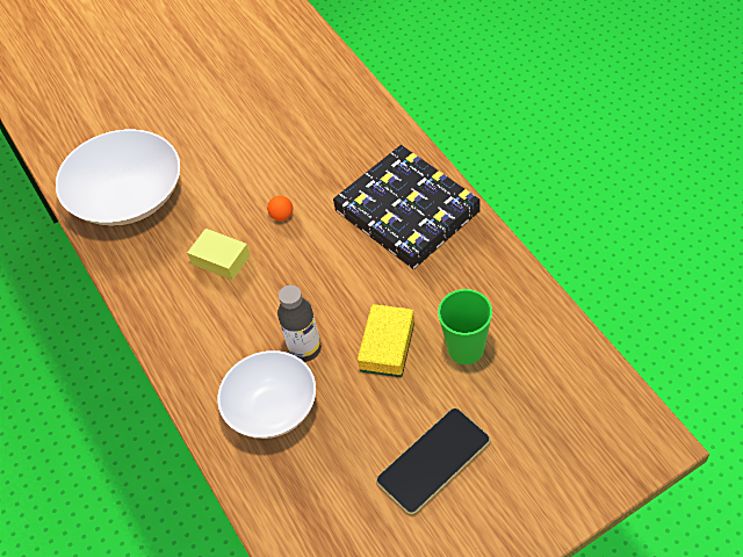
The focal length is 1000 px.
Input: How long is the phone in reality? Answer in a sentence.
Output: The overall length of the phone works out to 0.15m.
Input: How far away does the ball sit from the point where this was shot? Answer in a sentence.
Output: Along the camera's viewing axis, the ball is 1.56m out.
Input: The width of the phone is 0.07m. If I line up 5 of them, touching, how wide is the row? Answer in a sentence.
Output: Going by the figure you gave, it's 0.35m.
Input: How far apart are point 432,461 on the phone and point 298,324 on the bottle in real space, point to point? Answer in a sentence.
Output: The direct distance between point 432,461 on the phone and point 298,324 on the bottle works out to 0.25m.
